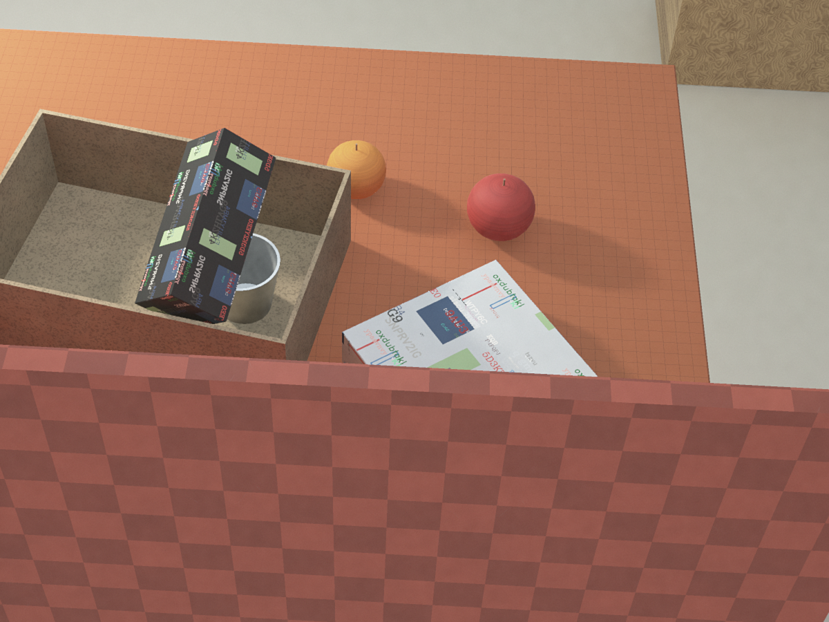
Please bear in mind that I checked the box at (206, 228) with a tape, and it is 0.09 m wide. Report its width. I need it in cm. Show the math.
Actual span ≈ 9.0 cm (given)
No estimate is needed, so the answer is 9.0 cm.
